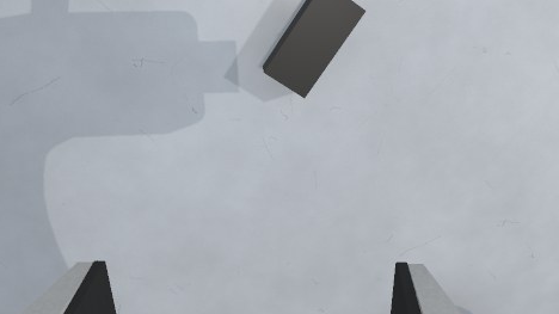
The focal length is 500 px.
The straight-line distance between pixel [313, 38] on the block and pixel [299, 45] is 0.009 metres.
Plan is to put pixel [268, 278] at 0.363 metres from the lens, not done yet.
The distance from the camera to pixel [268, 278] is 0.366 metres.
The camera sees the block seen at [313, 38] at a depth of 0.281 metres.
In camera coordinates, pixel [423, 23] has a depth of 0.299 metres.
